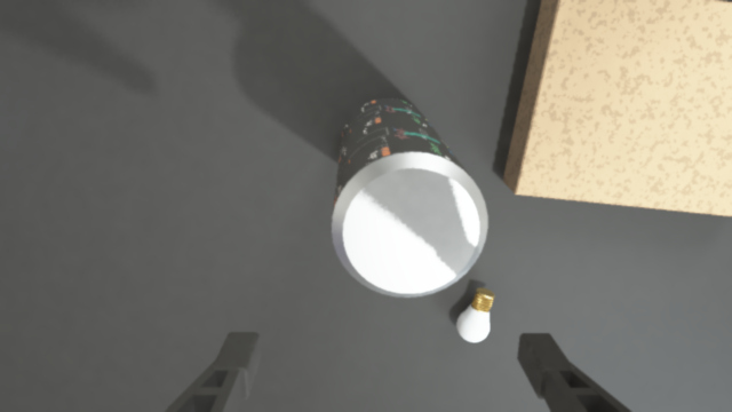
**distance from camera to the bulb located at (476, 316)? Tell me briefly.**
Estimated at 312 mm.

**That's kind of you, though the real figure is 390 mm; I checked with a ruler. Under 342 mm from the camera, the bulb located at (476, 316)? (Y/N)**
N.

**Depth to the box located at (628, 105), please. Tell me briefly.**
325 mm.

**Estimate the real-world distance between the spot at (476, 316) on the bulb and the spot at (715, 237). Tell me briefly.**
Straight line: 200 mm.

